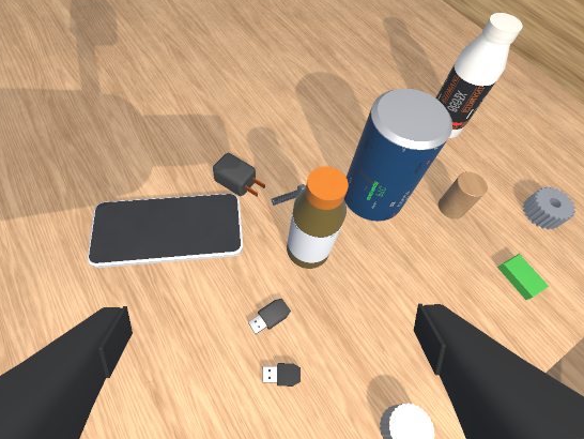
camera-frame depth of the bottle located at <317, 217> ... 11.1 inches
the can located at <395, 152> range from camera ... 11.7 inches
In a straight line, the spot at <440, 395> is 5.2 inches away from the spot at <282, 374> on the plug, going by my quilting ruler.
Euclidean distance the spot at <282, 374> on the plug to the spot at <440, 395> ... 5.2 inches
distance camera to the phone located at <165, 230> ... 14 inches
